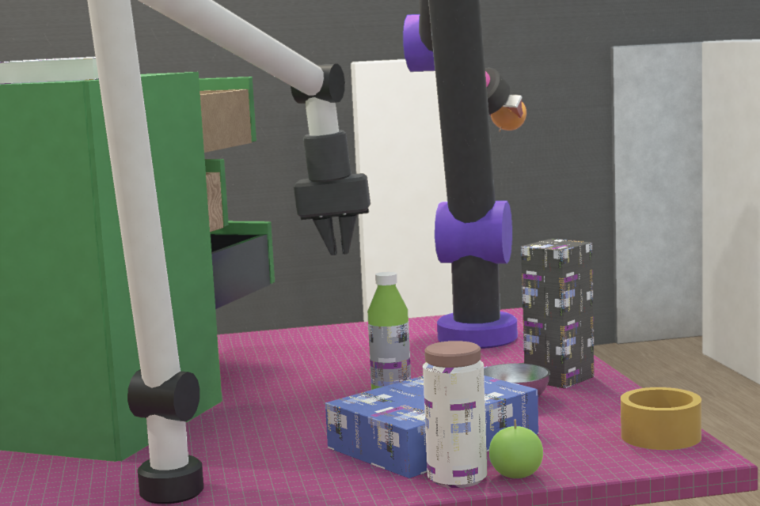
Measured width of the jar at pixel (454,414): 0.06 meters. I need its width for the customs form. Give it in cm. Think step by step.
Actual size ≈ 6.0 cm, as given
No estimate is needed, so the answer is 6.0 cm.
